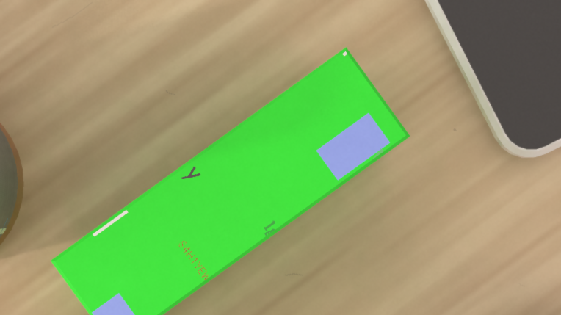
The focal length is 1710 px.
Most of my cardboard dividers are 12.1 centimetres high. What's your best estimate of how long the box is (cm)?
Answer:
8.5
